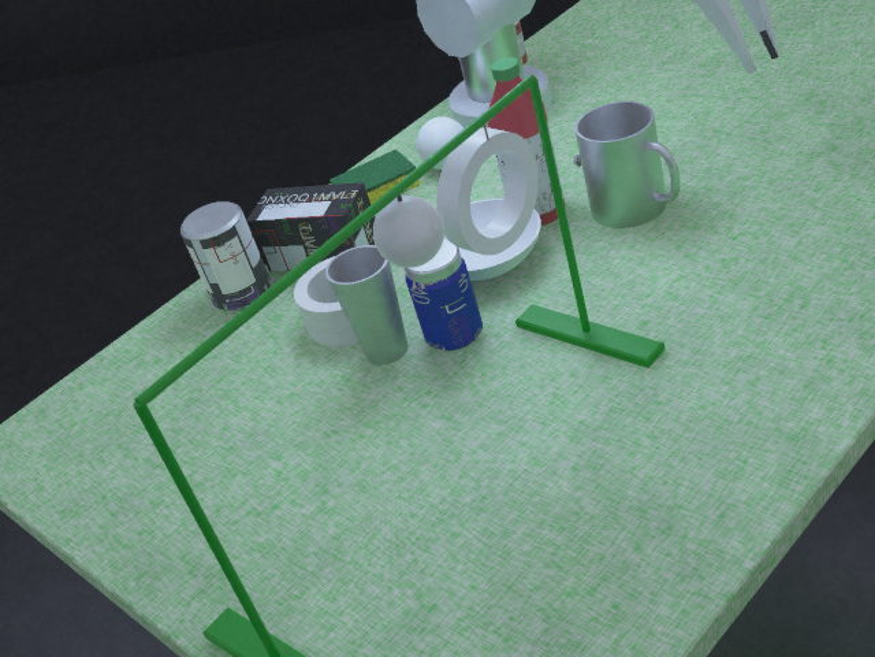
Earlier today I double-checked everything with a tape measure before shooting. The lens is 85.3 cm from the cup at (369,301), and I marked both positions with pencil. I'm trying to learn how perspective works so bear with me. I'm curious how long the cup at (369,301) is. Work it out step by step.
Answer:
Distance = 85.3 cm, as given
Edge pixels: (347, 249), (401, 356)
Size in pixels = √((401 − 347)² + (356 − 249)²) = 120 px
Focal length ≈ 1150 px
Actual size = distance × size in pixels ÷ focal length = 85.3 × 120 ÷ 1150 = 8.9 cm
